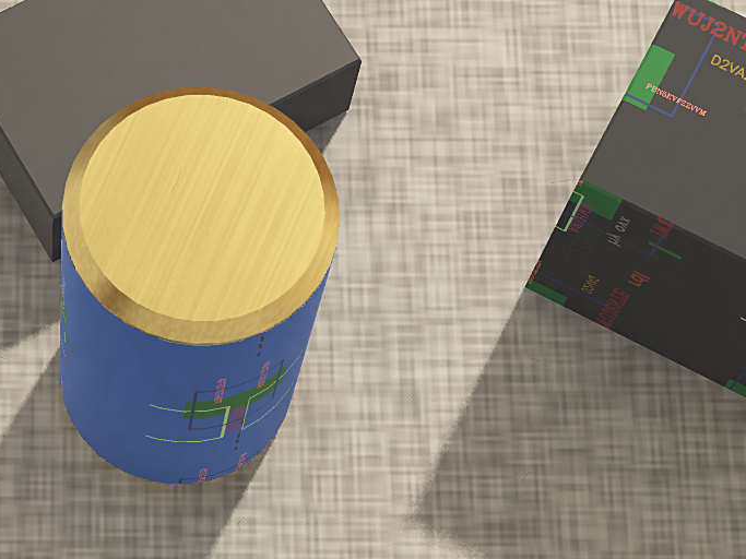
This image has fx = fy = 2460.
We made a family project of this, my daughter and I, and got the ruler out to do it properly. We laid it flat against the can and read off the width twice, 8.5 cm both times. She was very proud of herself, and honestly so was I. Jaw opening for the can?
8.5 cm.
